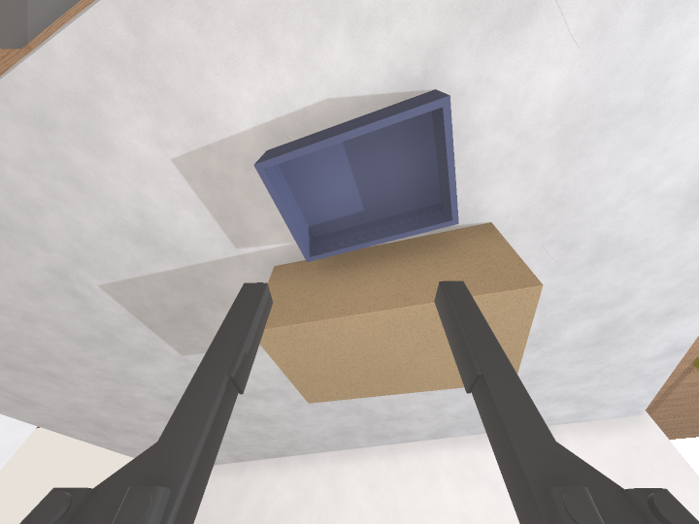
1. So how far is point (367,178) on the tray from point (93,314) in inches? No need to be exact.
roughly 17 inches
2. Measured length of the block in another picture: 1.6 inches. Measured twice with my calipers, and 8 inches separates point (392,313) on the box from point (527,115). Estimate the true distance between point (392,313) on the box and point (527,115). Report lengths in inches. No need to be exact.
8 inches
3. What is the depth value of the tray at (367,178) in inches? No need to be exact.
roughly 10 inches
